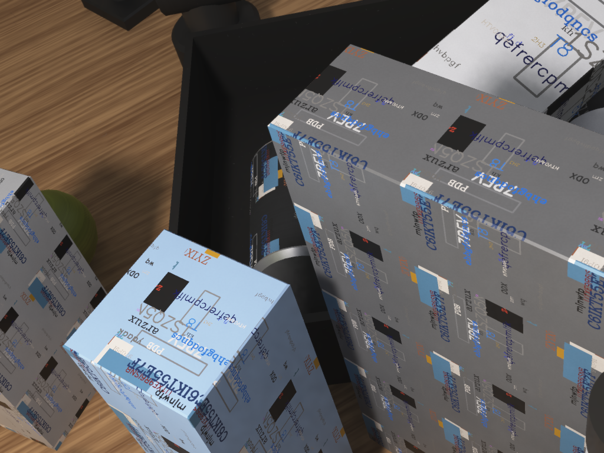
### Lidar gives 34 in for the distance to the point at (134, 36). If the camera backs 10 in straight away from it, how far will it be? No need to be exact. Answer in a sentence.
Going by the figure you gave, it's 44 in.

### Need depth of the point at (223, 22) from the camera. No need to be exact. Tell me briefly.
30 in.

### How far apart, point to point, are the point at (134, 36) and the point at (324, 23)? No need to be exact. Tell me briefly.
9 in

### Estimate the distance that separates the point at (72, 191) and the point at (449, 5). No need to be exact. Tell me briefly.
Straight line: 14 in.

